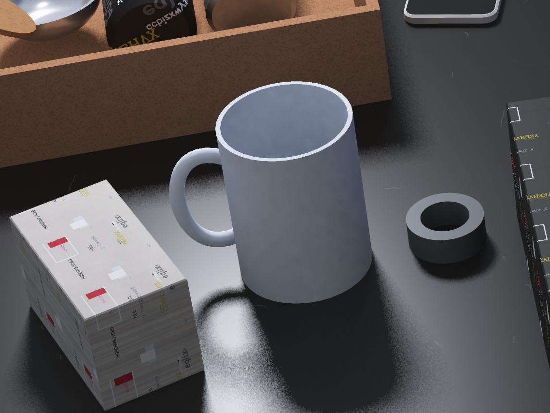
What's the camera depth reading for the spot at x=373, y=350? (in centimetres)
About 164cm.
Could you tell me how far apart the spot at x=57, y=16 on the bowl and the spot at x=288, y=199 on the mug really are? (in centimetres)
About 40cm.
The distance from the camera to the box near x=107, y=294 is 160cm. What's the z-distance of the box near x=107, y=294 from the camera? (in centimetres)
160cm.
